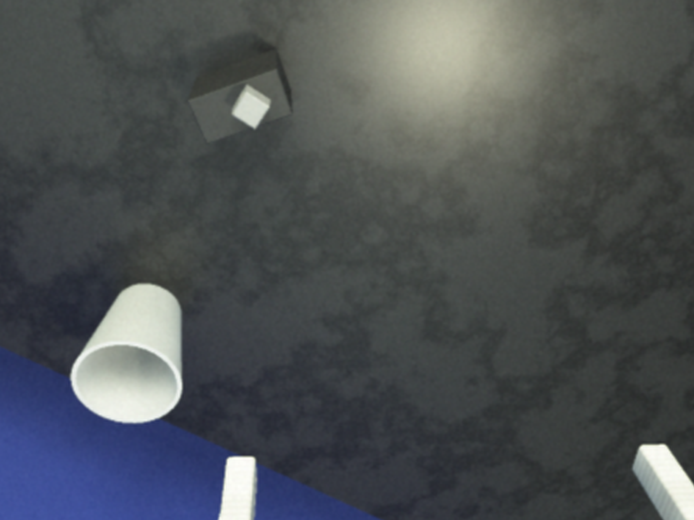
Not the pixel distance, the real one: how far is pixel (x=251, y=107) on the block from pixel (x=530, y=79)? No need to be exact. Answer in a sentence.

A straight line from pixel (x=251, y=107) on the block to pixel (x=530, y=79) would be 21 cm long.

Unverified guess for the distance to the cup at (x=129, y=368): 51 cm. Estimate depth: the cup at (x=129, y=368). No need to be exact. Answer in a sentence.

Relative to the camera, the cup at (x=129, y=368) sits at a depth of 52 cm.

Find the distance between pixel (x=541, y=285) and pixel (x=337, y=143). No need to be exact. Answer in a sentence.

Taking depth into account, pixel (x=541, y=285) and pixel (x=337, y=143) are 23 cm apart.

